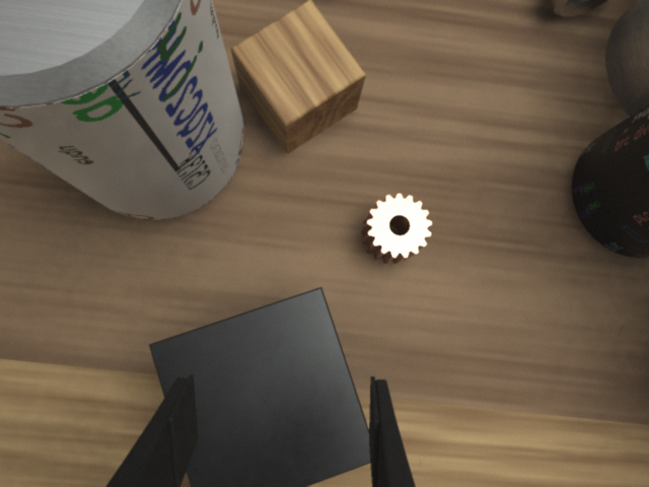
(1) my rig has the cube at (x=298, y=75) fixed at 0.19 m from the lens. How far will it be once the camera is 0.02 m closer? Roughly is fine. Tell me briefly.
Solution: Going by the figure you gave, it's 0.17 m.
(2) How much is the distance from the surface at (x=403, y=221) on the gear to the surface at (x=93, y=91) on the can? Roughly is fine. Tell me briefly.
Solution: It comes to 0.12 m.
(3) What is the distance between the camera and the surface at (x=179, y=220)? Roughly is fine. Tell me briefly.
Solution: Depth: 0.21 m.
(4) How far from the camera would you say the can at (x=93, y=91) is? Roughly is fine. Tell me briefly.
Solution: Depth: 0.11 m.
